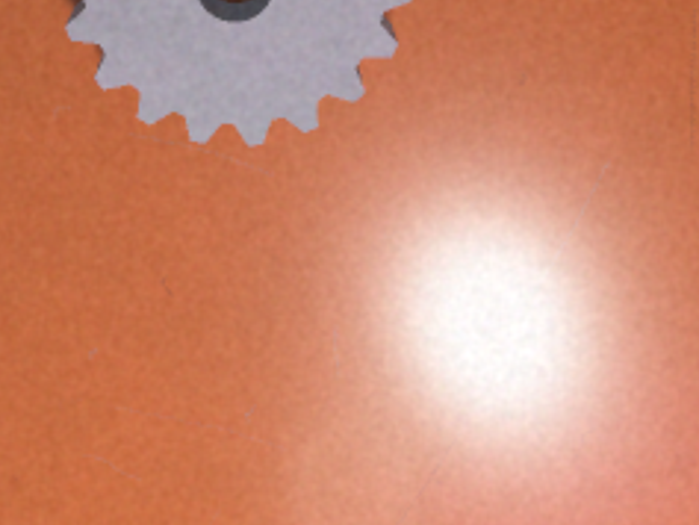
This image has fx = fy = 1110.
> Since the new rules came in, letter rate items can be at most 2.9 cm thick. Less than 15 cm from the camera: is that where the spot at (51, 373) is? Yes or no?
no
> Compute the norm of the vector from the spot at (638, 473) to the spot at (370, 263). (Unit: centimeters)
As the crow flies, the spot at (638, 473) to the spot at (370, 263) is 7.5 cm.
